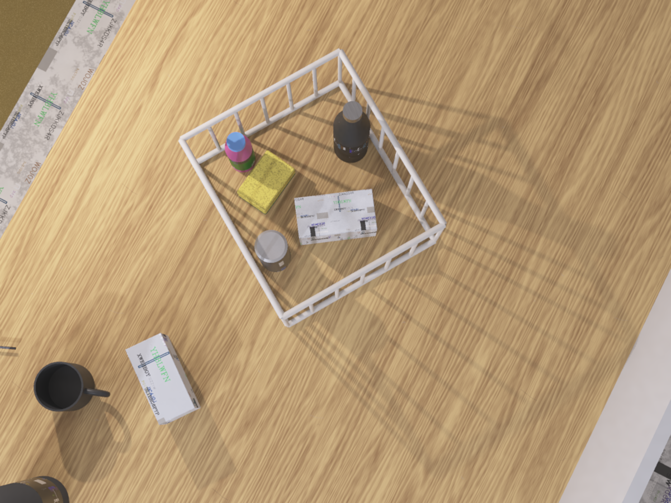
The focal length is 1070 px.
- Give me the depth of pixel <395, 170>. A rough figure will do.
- 6 ft.
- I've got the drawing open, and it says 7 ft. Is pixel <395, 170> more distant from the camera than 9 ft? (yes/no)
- No.
